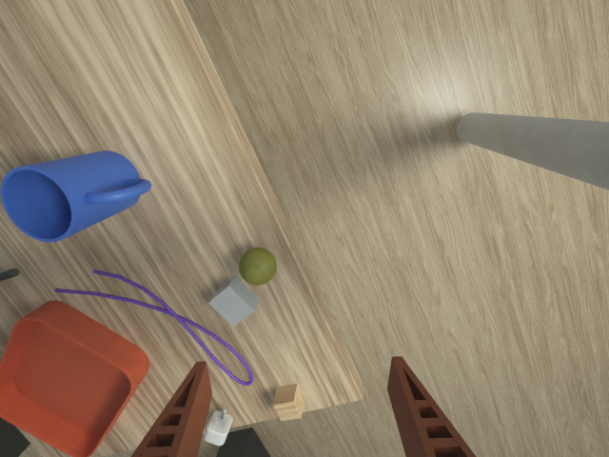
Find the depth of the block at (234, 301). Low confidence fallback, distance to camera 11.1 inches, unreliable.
~14.5 inches
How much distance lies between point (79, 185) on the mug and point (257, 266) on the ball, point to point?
~6.6 inches
